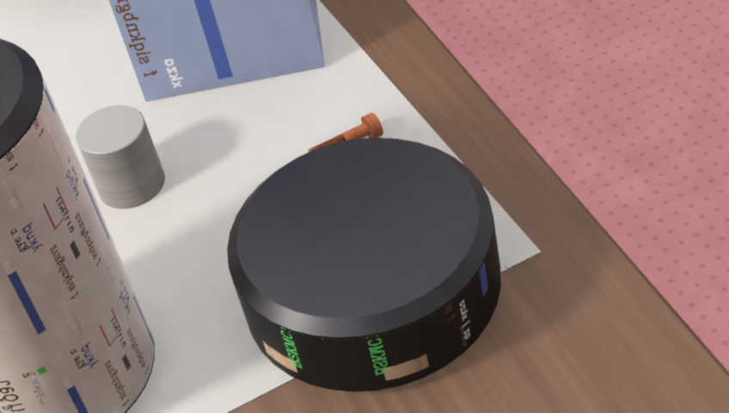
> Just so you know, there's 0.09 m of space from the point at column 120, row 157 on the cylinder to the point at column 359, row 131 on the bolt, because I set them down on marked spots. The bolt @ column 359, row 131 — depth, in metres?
0.54 m
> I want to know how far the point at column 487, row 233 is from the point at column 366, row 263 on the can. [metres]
0.04 m
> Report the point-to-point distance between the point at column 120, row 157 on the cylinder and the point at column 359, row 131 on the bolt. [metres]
0.09 m
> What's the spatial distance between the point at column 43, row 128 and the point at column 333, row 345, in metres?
0.11 m
